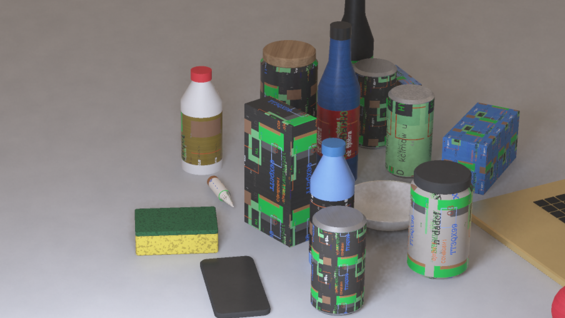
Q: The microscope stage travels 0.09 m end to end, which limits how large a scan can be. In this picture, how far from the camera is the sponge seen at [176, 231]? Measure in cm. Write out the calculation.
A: True size: about 10.7 cm
Opposite edges: (135, 232), (217, 229)
Size in pixels = sqrt((217 - 135)^2 + (232 - 229)^2) = 82 px
Focal length: about 1710 px
Depth = focal length * true size / size in pixels = 1710 * 10.7 / 82 = 223.1 cm
